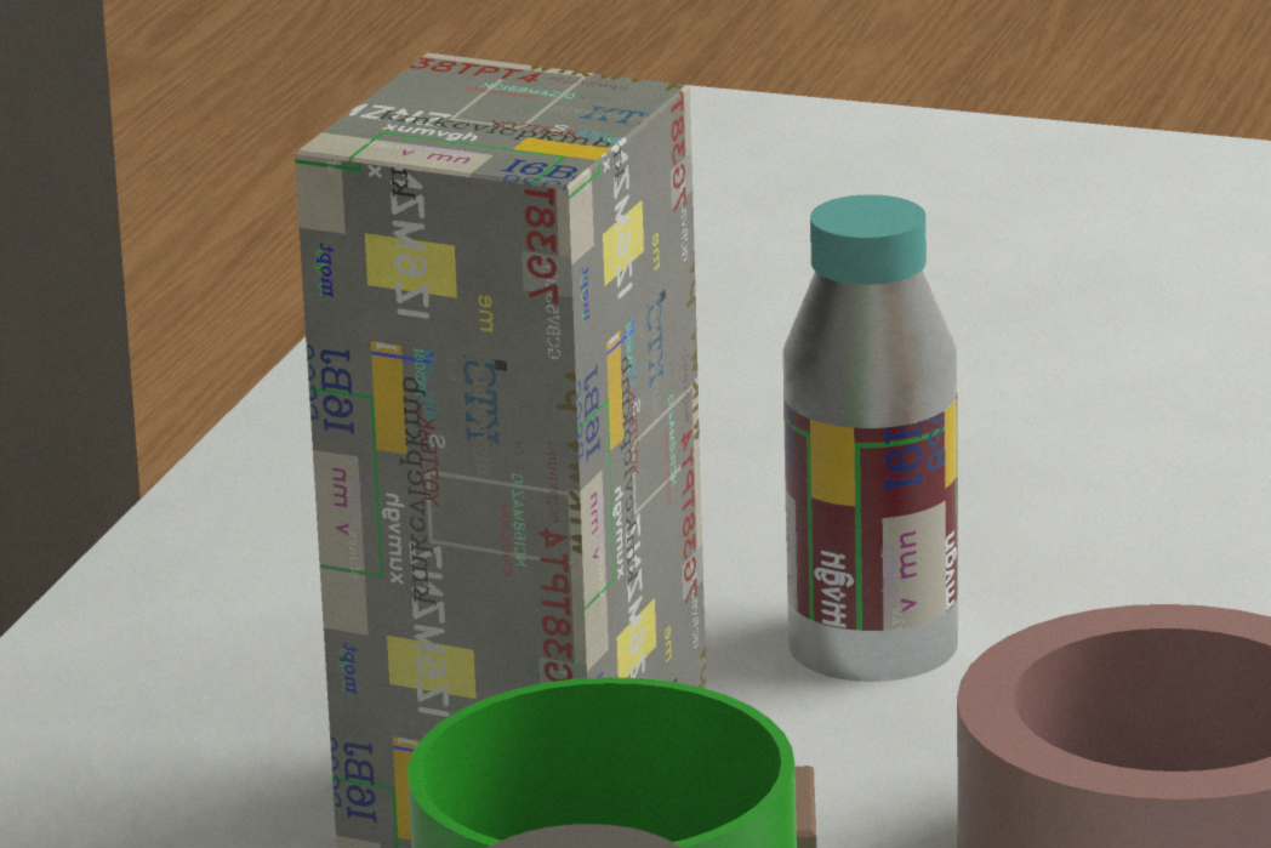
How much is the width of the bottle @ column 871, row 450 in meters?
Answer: 0.04 m
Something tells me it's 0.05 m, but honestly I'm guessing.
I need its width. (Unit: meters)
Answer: 0.04 m
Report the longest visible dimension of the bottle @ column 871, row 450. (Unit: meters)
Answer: 0.13 m
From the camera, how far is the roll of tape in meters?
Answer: 1.31 m
